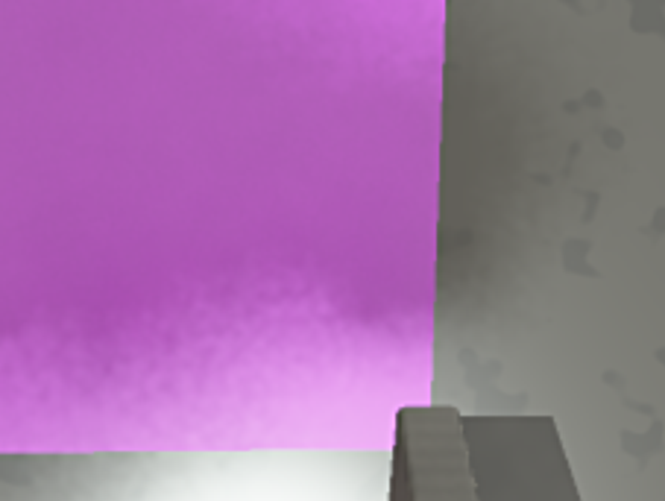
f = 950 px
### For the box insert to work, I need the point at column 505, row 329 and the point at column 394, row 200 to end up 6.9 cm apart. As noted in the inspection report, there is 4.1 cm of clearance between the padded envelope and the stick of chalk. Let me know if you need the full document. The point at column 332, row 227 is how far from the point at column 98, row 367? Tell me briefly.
Straight line: 3.6 cm.

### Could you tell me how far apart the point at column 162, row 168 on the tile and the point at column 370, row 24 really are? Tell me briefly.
About 3.2 cm.

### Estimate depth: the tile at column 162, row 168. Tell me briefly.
Depth: 12.2 cm.

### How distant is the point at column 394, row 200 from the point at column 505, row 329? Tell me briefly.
It's about 2.6 cm.

